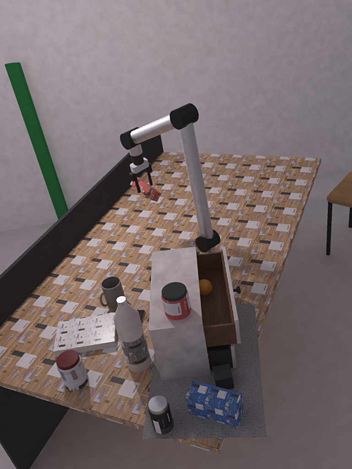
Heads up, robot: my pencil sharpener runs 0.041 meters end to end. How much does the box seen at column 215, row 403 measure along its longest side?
0.2 meters.
